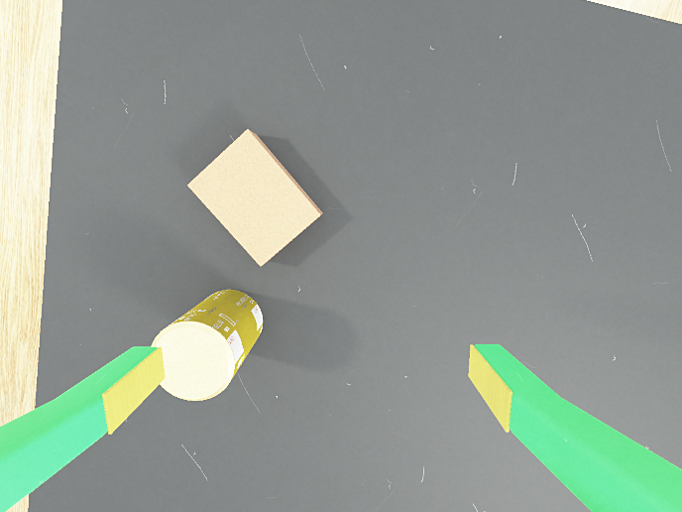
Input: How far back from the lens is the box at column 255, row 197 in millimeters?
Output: 344
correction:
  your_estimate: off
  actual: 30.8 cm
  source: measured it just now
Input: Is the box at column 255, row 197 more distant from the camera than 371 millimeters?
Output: no
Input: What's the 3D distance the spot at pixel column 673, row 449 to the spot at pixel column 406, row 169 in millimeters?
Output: 431
